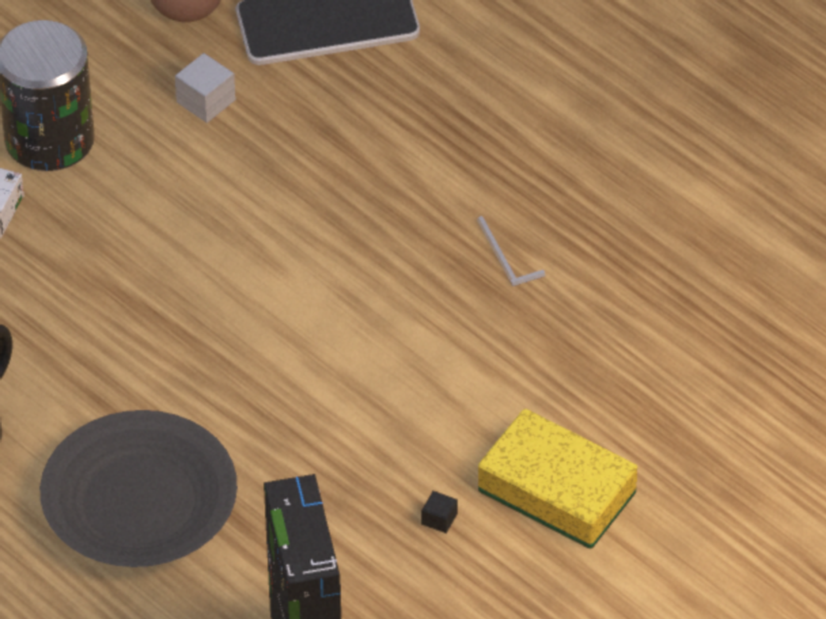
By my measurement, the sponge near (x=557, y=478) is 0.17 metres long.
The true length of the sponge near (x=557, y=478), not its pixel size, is 0.17 metres.
